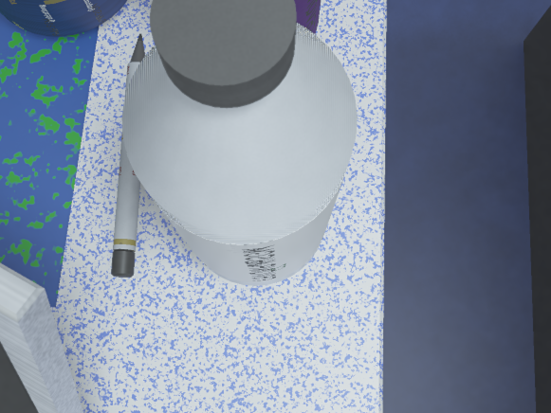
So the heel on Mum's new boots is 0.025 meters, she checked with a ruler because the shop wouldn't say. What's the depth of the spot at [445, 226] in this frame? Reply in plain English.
Along the camera's viewing axis, the spot at [445, 226] is 1.174 meters out.
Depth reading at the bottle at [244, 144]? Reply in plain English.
The distance between the lens and the bottle at [244, 144] is 0.172 meters.
